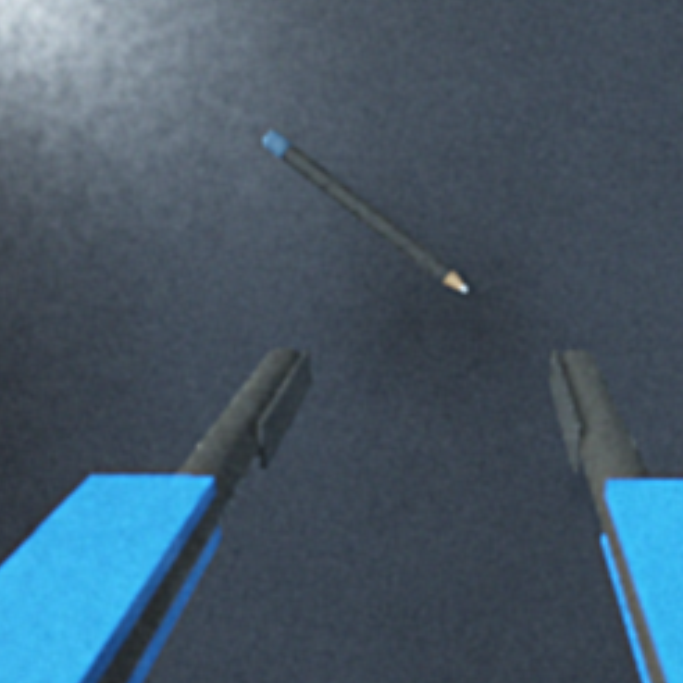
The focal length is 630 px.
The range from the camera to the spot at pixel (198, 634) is 276 mm.
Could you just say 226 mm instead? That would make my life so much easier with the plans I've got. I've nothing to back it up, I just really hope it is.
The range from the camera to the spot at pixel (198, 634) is 276 mm.
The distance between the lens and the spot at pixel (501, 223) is 227 mm.
